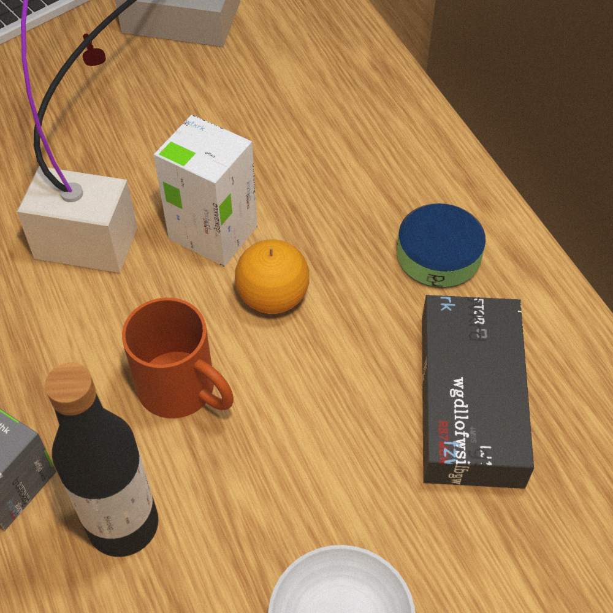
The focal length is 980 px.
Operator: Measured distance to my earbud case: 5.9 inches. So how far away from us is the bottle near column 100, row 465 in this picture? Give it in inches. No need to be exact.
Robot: 27 inches
